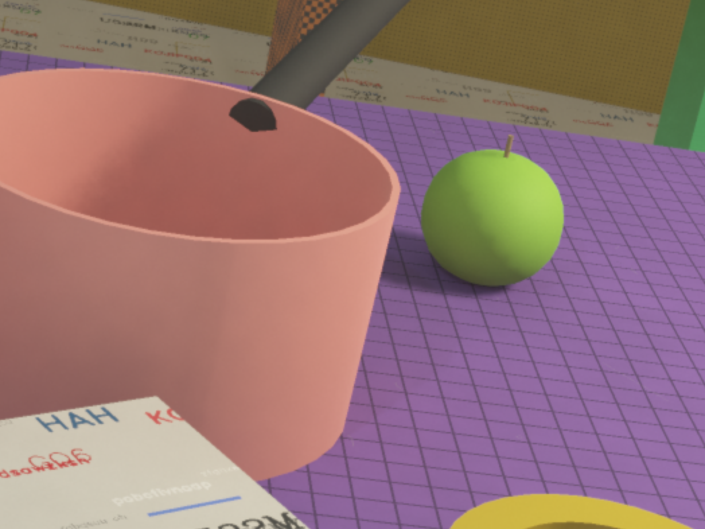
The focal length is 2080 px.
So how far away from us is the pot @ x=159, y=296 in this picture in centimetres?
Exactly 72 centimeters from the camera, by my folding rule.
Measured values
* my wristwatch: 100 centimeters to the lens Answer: 72 centimeters
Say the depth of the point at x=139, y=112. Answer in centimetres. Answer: 87.3 centimeters
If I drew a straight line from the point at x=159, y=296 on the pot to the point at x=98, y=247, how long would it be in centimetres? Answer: 2.7 centimeters
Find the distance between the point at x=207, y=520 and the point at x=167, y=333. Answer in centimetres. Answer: 10.6 centimeters
